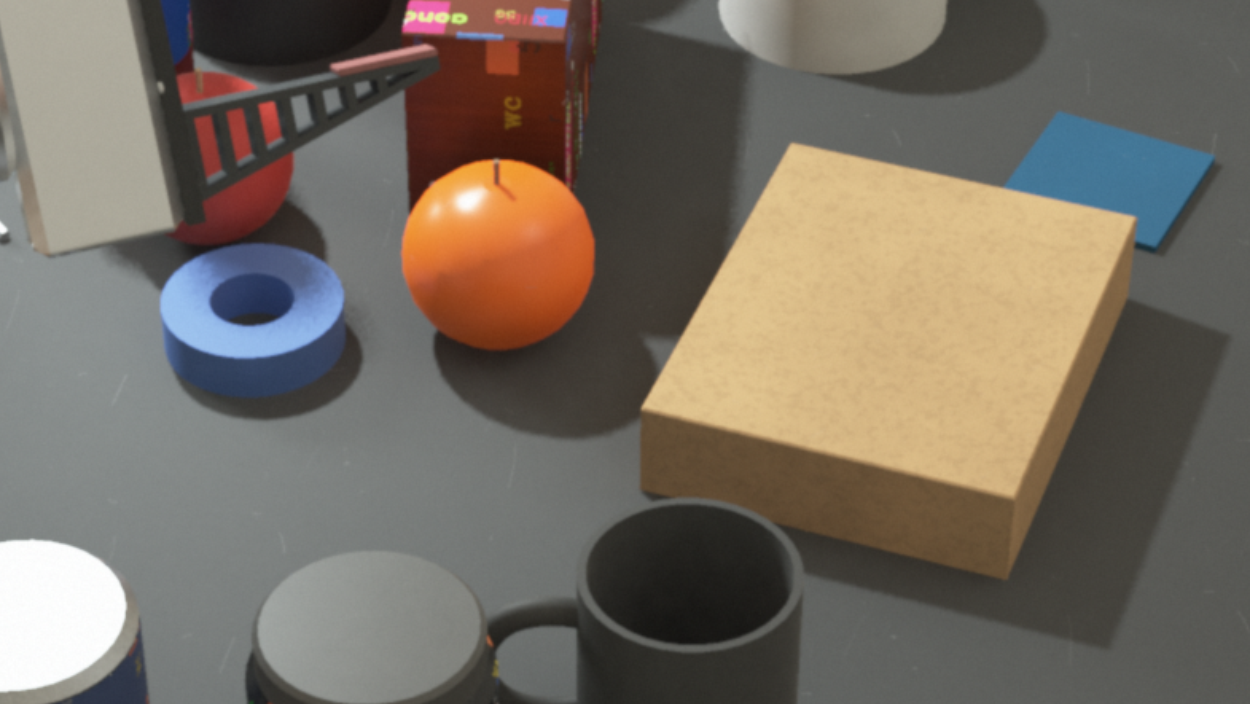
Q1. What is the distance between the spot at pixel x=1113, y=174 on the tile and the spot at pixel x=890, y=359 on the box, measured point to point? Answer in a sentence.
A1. I get 19 centimetres.

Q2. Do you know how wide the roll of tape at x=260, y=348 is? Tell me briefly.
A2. Approximately 7 centimetres.

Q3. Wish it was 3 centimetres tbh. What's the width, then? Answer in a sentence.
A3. I'd say 7 centimetres.

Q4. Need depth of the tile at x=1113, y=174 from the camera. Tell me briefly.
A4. Around 144 centimetres.

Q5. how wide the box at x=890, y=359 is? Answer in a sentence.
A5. It measures about 14 centimetres.

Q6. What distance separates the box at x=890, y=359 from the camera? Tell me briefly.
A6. Looks like 130 centimetres.

